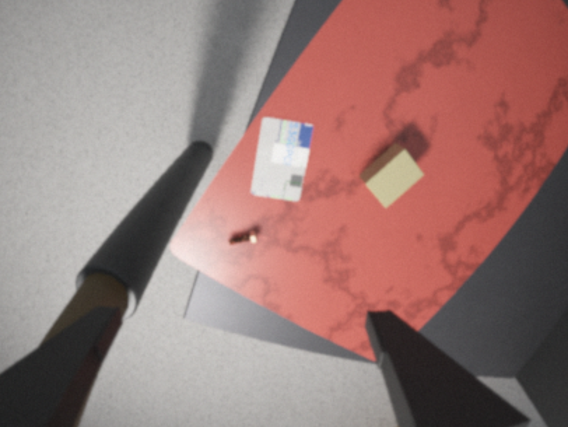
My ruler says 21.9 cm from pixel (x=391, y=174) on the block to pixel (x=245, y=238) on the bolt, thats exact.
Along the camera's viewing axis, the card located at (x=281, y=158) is 47.5 cm out.
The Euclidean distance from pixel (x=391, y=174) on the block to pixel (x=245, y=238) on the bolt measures 21.9 cm.
